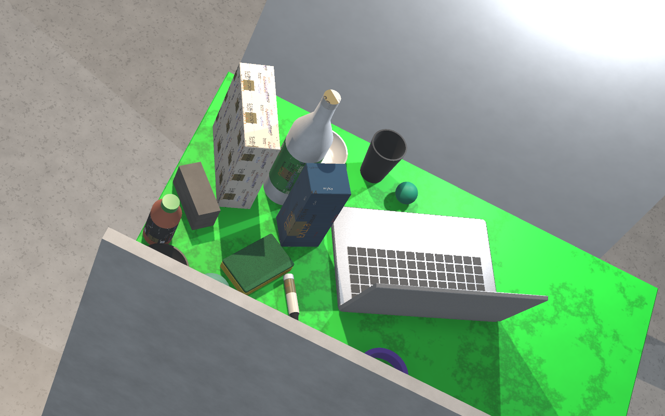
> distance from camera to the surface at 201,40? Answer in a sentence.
The camera is 3.61 meters from the surface at 201,40.
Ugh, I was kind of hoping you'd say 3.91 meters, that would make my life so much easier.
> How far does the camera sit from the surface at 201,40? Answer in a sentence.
It's 3.61 meters away.
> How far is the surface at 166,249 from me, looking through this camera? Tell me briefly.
Approximately 2.31 meters.
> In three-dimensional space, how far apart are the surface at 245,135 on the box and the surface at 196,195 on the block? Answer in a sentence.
It's about 0.16 meters.
